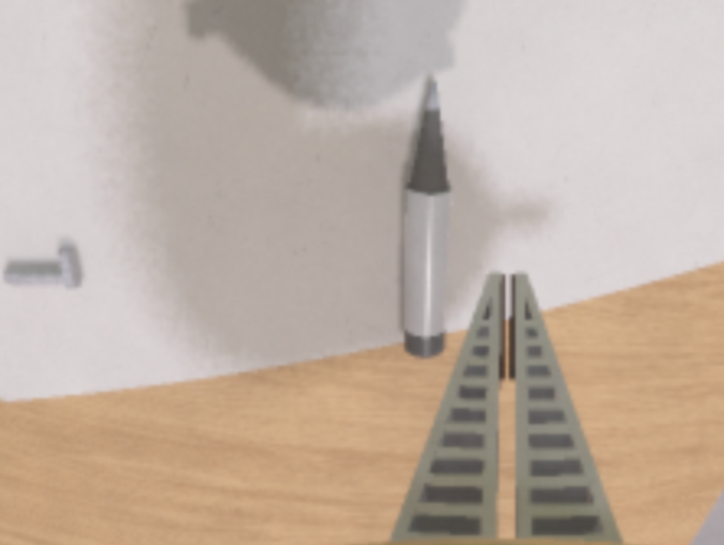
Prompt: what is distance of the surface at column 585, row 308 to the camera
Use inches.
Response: 10.4

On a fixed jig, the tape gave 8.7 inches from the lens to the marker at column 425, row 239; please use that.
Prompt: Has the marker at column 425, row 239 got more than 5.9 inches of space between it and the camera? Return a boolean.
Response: true

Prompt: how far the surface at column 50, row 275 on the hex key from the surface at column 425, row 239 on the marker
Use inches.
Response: 5.9

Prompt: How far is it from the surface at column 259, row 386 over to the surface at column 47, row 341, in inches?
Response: 3.8

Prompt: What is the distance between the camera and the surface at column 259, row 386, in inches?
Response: 10.5

